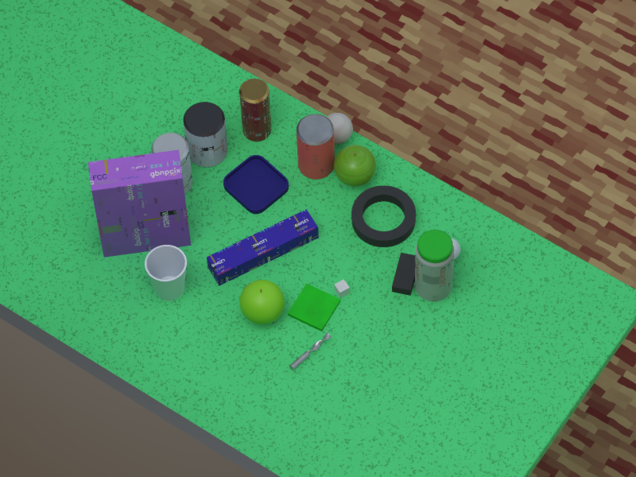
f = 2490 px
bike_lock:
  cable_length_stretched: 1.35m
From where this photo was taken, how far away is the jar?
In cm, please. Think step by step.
Real size ≈ 6.4 cm
Opposite edges: (415, 265), (452, 265)
Size in the image = 452 − 415 = 37 px
Depth = focal length × real size ÷ size in the image = 2490 × 6.4 ÷ 37 = 430.7 cm
